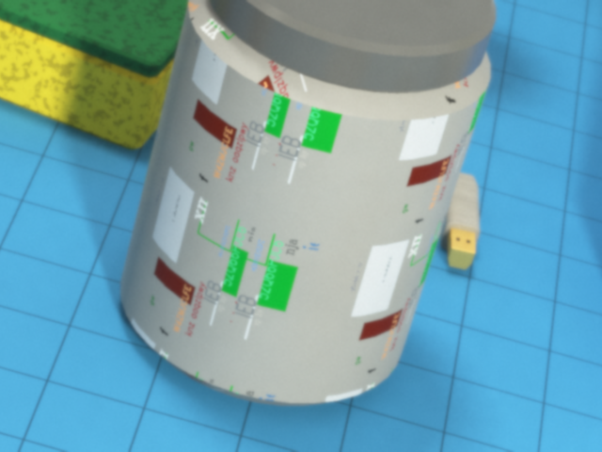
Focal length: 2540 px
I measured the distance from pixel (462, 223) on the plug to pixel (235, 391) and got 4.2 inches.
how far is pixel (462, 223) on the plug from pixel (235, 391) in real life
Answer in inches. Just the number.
4.2
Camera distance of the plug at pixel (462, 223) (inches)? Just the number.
26.9
